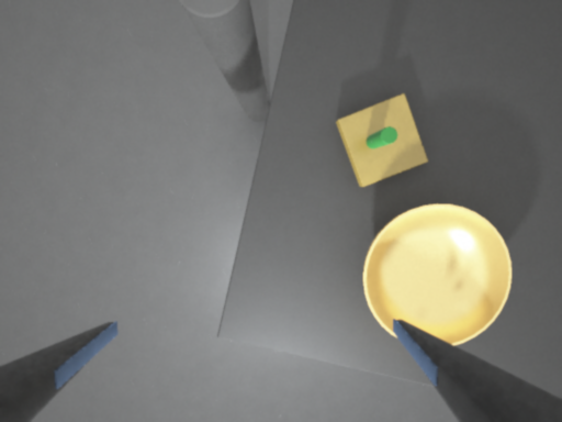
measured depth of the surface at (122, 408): 53 inches.
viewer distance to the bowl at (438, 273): 19 inches.
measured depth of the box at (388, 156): 17 inches.
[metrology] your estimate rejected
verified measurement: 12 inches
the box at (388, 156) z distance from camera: 12 inches.
